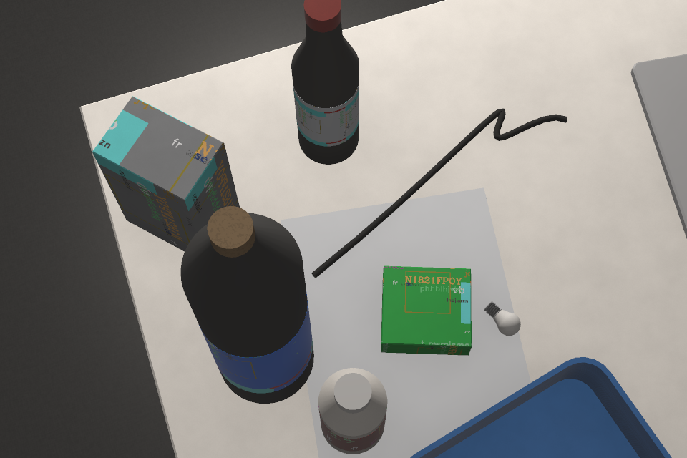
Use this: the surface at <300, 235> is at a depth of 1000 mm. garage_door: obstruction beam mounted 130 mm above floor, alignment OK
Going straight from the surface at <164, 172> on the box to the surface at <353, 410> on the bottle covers 243 mm.
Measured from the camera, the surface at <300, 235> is 1000 mm away.
